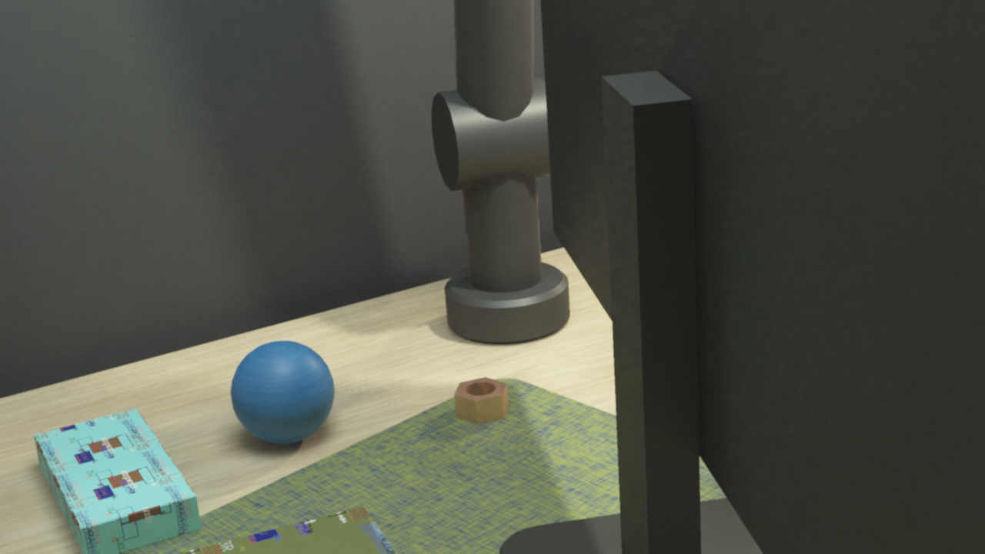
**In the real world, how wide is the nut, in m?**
0.035 meters

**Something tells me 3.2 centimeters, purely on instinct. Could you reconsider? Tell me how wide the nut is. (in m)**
0.035 meters

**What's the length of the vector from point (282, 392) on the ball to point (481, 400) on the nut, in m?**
0.13 meters

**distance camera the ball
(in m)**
0.919 meters

